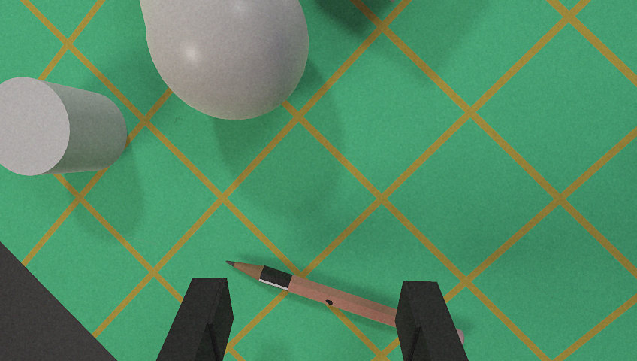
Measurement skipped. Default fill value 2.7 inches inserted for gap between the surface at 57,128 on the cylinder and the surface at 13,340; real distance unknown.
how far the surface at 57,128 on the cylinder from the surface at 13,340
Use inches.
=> about 64.1 inches
